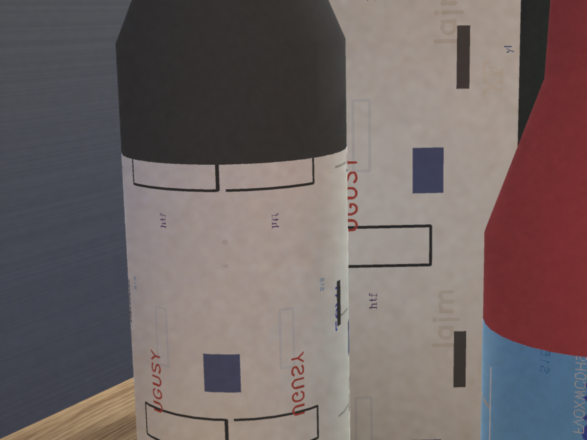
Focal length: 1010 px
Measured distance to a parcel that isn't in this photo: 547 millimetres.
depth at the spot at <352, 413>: 450 millimetres.
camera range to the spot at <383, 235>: 434 millimetres.
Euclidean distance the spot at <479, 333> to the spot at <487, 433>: 184 millimetres.
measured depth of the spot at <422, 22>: 416 millimetres.
